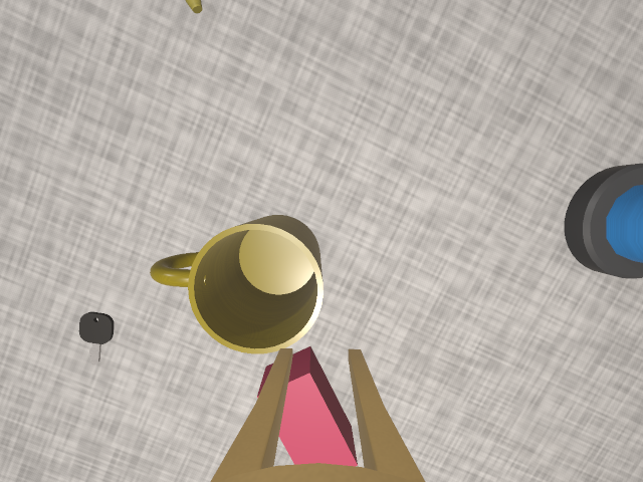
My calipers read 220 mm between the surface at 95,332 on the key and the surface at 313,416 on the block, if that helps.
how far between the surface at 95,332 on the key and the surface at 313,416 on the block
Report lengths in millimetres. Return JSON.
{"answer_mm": 220}
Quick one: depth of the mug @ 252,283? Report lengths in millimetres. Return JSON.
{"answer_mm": 275}
